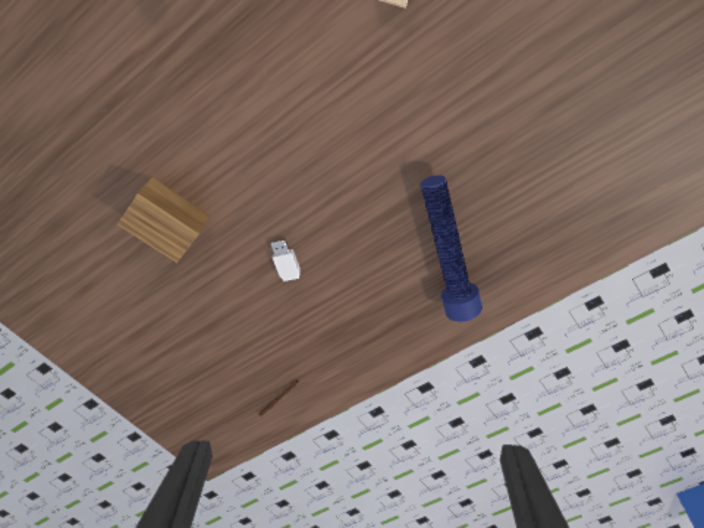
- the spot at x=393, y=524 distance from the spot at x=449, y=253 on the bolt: 173 centimeters
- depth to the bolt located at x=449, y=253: 42 centimeters
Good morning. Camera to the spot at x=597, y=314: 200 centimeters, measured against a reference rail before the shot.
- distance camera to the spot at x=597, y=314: 200 centimeters
